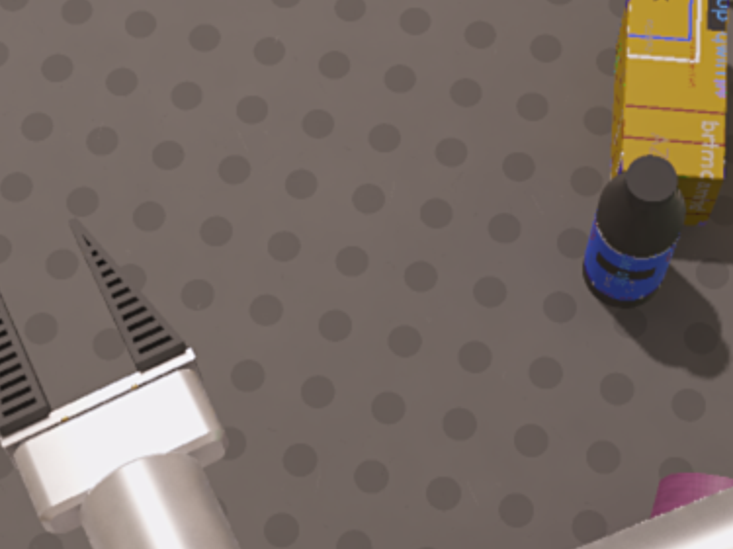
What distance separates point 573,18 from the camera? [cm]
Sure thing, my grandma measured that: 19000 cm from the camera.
I think there's been a mix-up: it looks like 132.4 cm, not 19000 cm.

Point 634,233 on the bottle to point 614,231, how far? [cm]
1.3 cm

